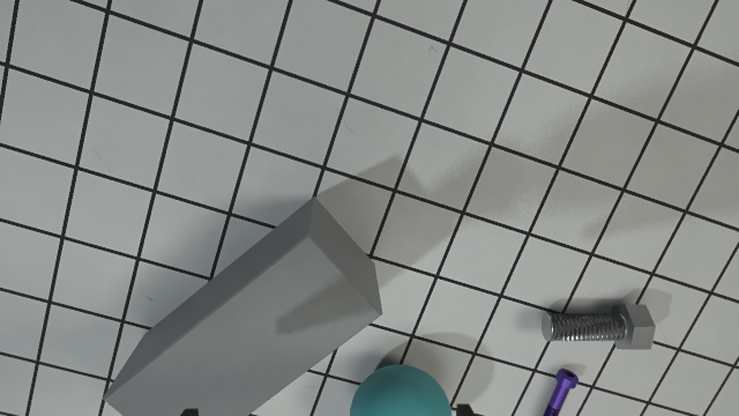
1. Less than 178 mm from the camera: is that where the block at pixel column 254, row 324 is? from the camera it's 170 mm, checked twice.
Yes.
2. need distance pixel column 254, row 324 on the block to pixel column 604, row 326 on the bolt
134 mm.
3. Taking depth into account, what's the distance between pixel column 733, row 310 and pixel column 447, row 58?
161 mm.
